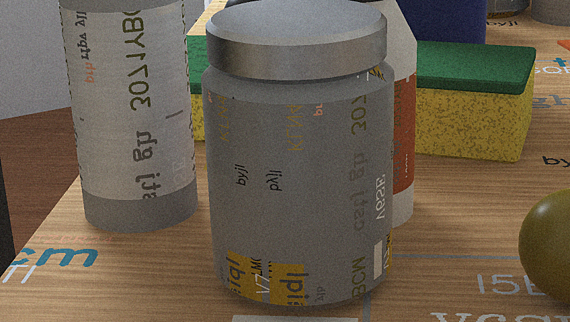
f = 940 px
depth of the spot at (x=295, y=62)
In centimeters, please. 28.6
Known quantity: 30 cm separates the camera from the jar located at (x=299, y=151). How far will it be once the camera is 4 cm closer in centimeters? 26
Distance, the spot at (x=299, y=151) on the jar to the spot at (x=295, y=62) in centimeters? 2.9
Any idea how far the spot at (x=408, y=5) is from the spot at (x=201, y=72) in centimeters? 11.8
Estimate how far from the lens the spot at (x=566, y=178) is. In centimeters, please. 43
